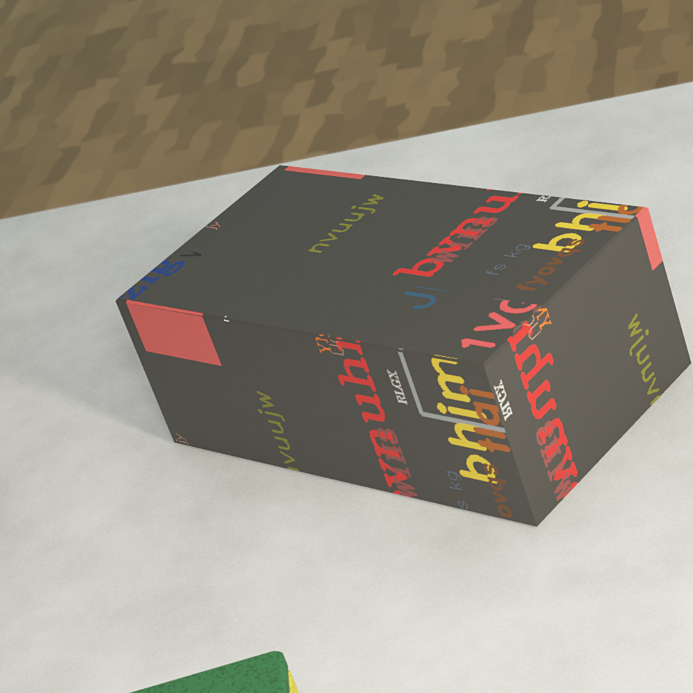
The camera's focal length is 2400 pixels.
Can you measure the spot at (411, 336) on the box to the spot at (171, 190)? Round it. 32 centimetres
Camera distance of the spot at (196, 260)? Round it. 85 centimetres
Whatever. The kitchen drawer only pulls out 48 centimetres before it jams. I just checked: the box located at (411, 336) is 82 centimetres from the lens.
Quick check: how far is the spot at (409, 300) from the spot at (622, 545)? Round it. 12 centimetres
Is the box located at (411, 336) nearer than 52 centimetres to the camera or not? nope
